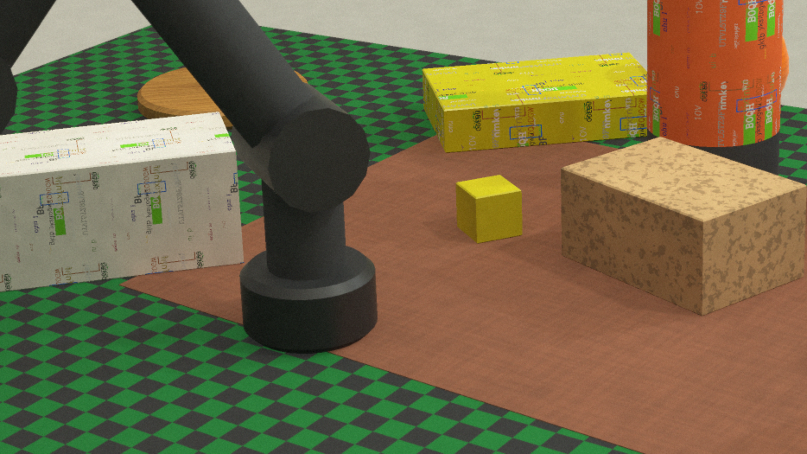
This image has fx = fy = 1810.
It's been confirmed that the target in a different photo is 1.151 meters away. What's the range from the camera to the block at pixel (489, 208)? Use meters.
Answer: 1.017
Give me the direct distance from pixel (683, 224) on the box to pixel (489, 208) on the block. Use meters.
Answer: 0.137
